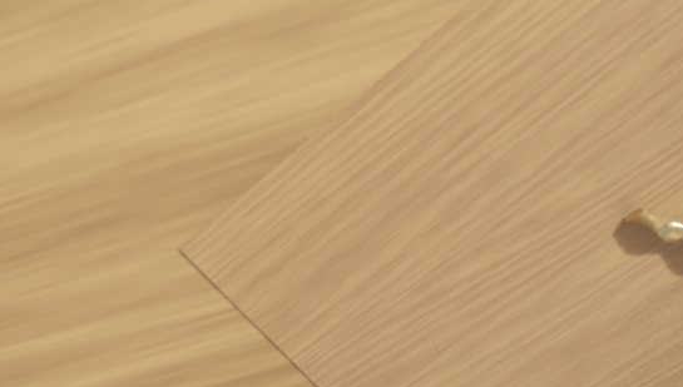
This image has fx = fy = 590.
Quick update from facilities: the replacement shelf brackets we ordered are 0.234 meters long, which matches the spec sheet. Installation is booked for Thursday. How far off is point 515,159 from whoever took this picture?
Roughly 0.164 meters.
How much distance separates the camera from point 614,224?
Roughly 0.171 meters.
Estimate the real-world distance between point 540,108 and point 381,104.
Roughly 0.042 meters.
